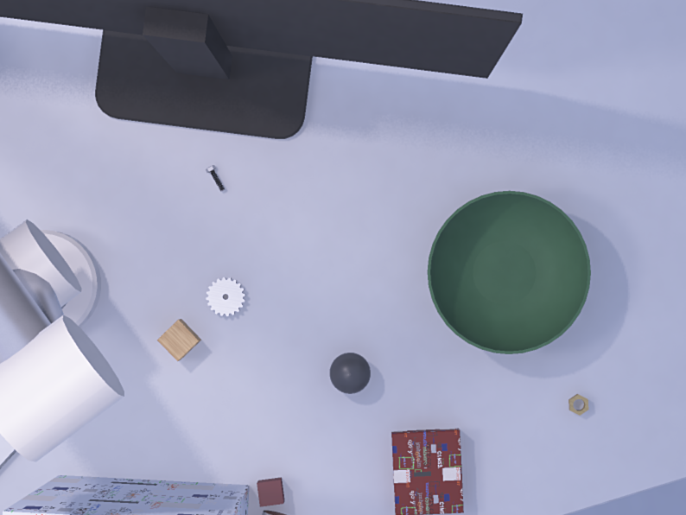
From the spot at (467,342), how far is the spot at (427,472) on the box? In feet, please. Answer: 0.5 ft.
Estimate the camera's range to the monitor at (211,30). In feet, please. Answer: 4.9 ft.
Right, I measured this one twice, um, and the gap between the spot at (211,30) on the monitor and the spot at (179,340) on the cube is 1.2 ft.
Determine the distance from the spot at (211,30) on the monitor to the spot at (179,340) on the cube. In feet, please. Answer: 1.2 ft.
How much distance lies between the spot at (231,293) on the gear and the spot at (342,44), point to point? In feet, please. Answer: 1.1 ft.
